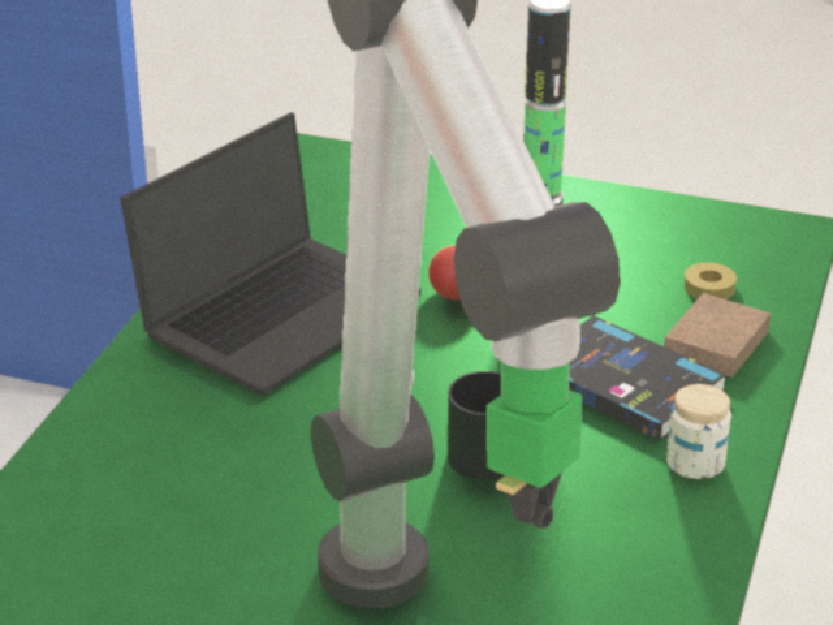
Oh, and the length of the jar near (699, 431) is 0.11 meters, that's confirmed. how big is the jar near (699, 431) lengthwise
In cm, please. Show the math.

Real size: about 11.0 cm (your figure)
Answer: 11.0 cm
